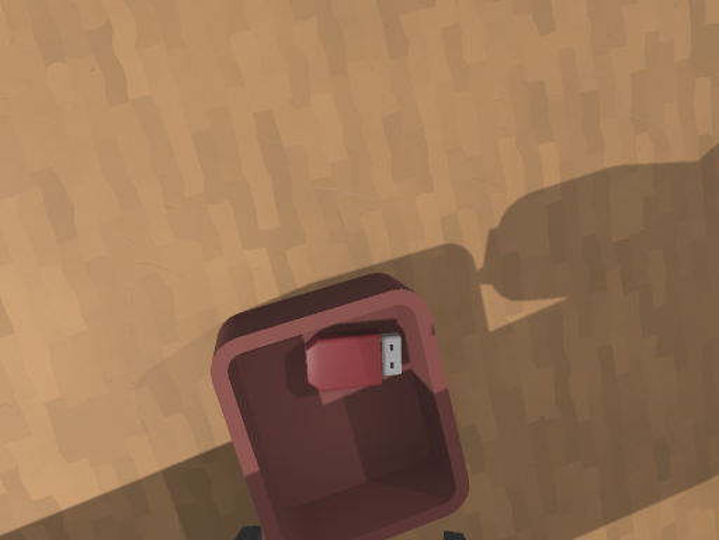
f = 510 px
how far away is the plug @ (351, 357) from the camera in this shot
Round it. 24 centimetres
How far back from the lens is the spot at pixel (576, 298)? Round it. 28 centimetres
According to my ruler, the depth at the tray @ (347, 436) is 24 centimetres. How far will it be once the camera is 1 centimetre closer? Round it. 23 centimetres
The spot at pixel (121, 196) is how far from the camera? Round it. 20 centimetres
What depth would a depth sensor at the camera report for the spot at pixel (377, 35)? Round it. 21 centimetres
